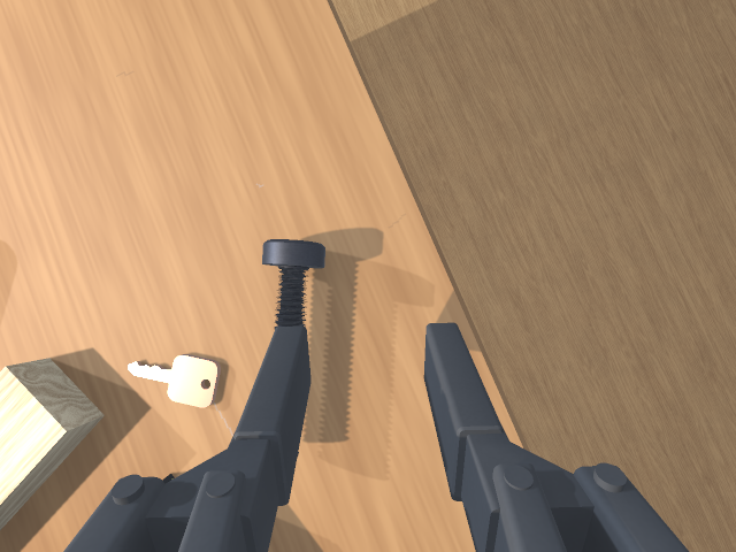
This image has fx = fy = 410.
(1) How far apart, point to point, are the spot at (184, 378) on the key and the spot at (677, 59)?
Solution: Around 46.6in
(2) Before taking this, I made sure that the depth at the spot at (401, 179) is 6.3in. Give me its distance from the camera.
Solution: 6.3in
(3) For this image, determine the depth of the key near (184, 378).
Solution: Around 6.4in
